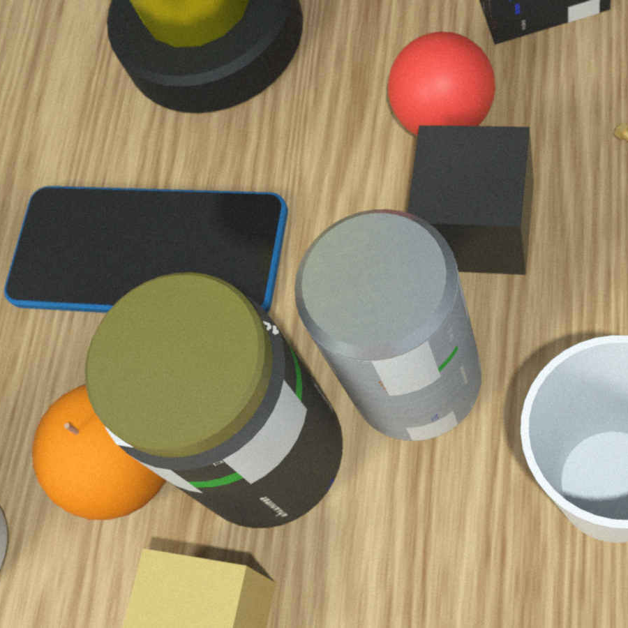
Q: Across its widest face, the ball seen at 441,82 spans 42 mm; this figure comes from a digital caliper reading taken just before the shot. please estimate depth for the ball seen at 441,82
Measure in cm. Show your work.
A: Physical size = 4.2 cm, as given
Endpoints: (388, 90), (493, 72)
Size in pixels = √((493 - 388)² + (90 - 72)²) = 107 px
Focal length ≈ 1050 px
Distance = focal length × physical size / size in pixels = 1050 × 4.2 / 107 = 41.2 cm
